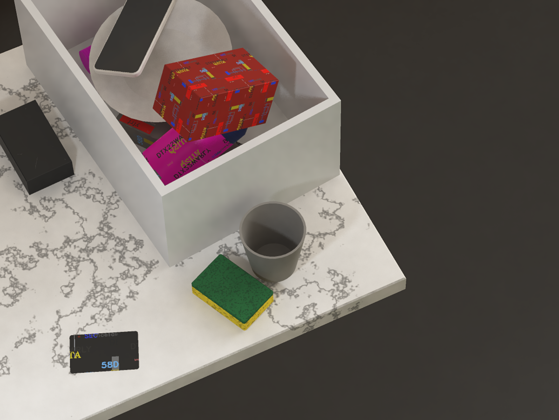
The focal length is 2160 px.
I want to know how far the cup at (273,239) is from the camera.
The depth is 2.77 metres.
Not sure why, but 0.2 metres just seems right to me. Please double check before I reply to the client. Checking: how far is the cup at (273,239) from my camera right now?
Depth: 2.77 metres.
